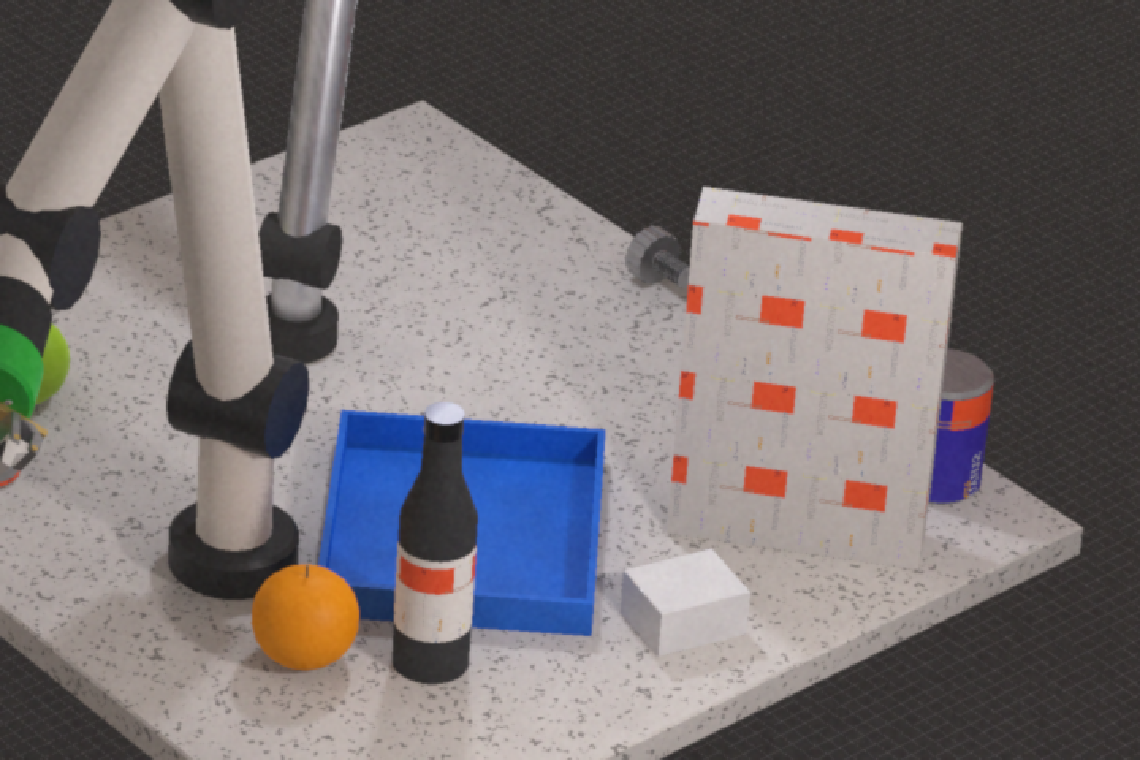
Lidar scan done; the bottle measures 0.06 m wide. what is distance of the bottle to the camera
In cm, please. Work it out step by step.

Actual size = 6.0 cm (your figure)
Edge pixels: (398, 541), (475, 545)
Size in the image = √((475 - 398)² + (545 - 541)²) = 77 px
Focal length ≈ 5100 px
Depth = focal length · actual size / size in the image = 5100 · 6.0 / 77 = 397.4 cm
